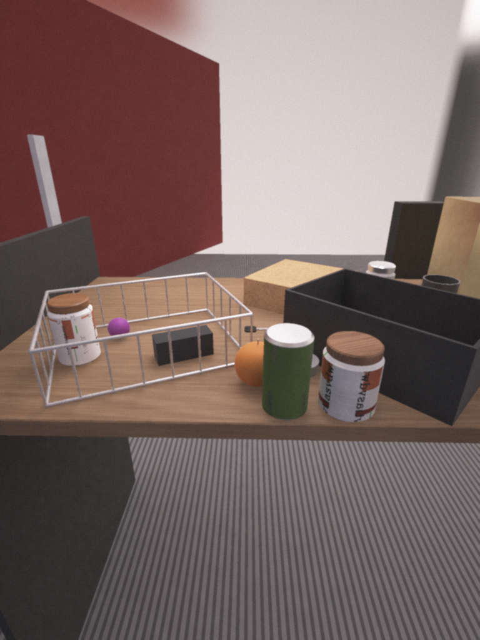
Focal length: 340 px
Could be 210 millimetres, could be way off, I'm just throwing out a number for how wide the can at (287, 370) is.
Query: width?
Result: I'd estimate 63 millimetres.
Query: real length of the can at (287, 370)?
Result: That's around 132 millimetres.
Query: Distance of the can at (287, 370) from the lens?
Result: 441 millimetres, roughly.
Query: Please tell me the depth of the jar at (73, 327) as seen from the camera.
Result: Estimated at 573 millimetres.
